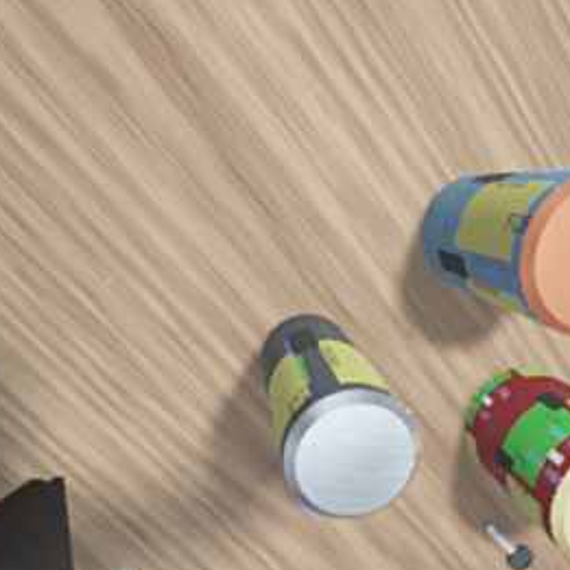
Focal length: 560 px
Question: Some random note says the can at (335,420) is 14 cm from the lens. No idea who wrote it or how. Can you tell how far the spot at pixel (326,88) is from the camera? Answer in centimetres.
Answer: Depth: 30.7 cm.

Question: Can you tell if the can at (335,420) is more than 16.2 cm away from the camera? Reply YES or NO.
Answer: YES

